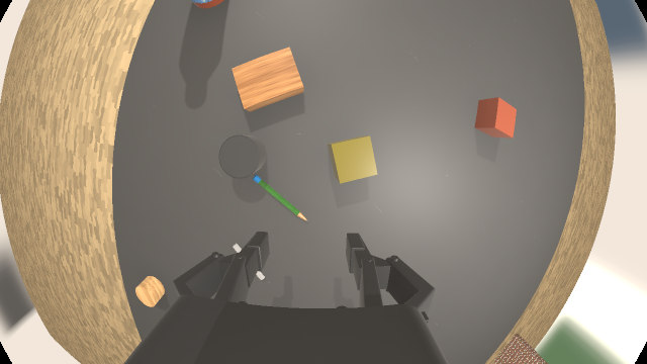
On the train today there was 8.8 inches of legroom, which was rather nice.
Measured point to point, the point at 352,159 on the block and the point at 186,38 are 10.9 inches apart.
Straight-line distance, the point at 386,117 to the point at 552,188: 17.9 inches.
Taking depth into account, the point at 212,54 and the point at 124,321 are 84.9 inches apart.
